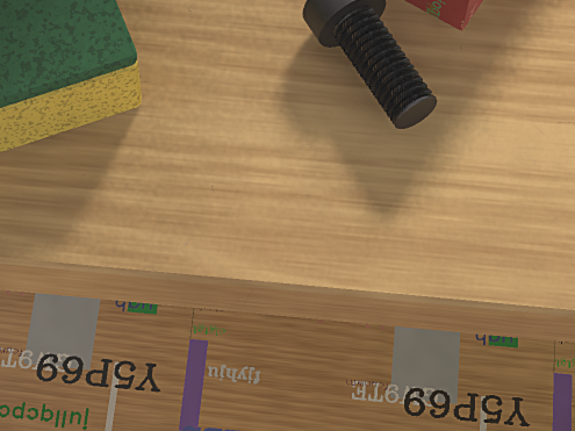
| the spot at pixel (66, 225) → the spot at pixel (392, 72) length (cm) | 13.7 |
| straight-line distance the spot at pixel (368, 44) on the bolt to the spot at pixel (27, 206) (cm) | 14.5 |
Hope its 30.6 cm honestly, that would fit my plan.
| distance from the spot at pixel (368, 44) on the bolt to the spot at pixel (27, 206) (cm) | 14.5 |
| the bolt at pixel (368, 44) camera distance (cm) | 64.5 |
